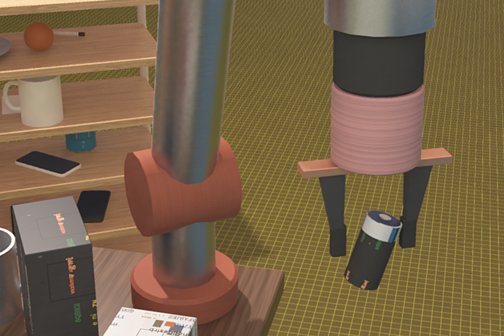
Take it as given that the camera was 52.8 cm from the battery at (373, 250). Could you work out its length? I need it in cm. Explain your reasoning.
Depth = 52.8 cm (as stated)
Edge pixels: (358, 287), (386, 213)
Span in pixels = sqrt((386 - 358)**2 + (287 - 213)**2) = 79 px
Focal length ~ 910 px
Real span = depth * span in pixels / focal length = 52.8 * 79 / 910 = 4.6 cm
